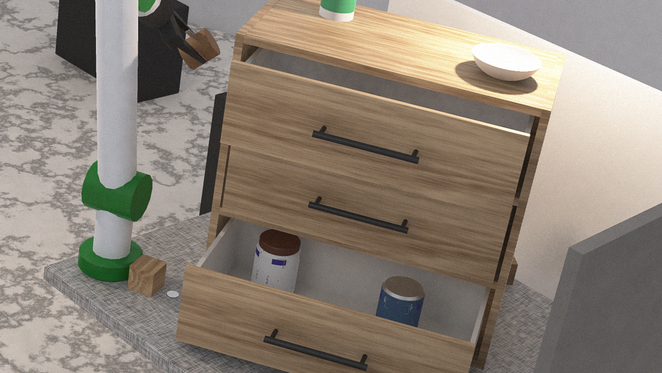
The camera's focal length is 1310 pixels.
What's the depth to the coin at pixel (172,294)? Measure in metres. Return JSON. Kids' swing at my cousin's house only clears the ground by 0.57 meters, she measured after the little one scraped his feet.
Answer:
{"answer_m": 2.3}
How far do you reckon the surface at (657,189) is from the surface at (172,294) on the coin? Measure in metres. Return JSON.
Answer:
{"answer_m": 0.9}
